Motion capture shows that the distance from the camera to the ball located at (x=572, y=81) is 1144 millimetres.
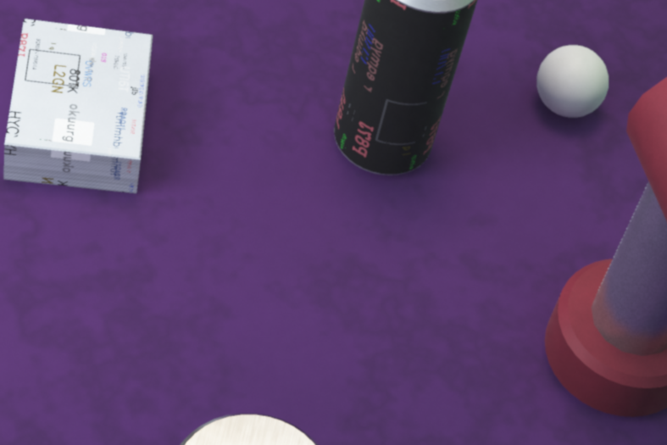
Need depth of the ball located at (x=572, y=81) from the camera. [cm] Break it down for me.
Distance from the camera = 114.4 cm (given)
Answer: 114.4 cm
